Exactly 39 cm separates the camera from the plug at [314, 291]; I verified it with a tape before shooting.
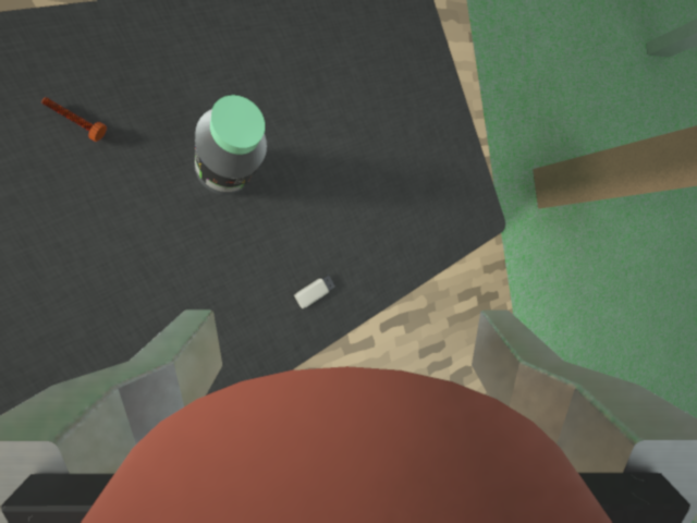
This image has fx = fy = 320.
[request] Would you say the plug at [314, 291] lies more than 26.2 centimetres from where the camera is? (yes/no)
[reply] yes
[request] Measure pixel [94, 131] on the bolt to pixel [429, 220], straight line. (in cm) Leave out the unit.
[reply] 40.5
